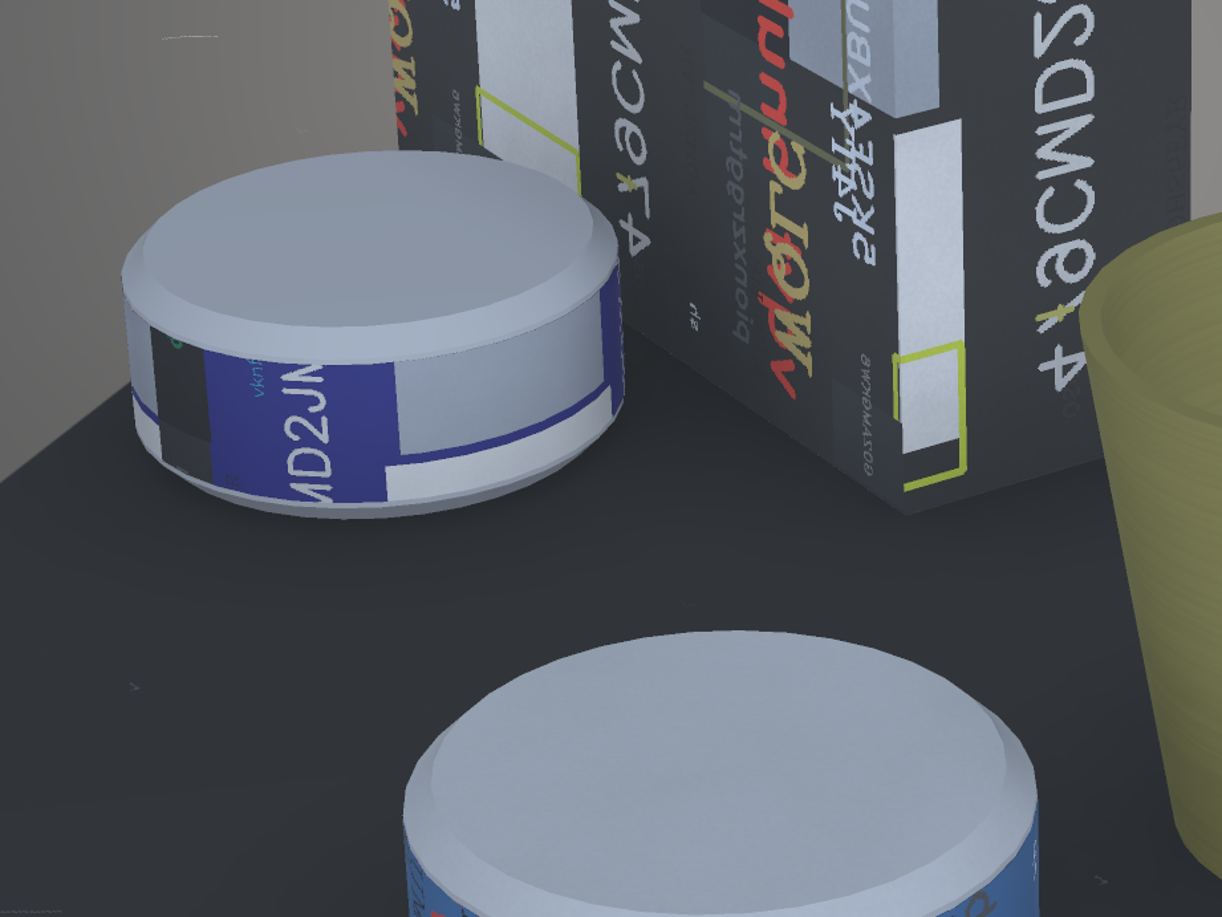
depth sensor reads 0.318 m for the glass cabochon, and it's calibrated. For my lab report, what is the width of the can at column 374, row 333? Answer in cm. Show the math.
Distance from the camera ≈ 79.6 cm
Edge pixels: (129, 357), (621, 312)
Size in the image = √((621 − 129)² + (357 − 312)²) = 494 px
Focal length ≈ 4720 px
Actual size = distance from the camera × size in the image / focal length = 79.6 × 494 / 4720 = 8.3 cm
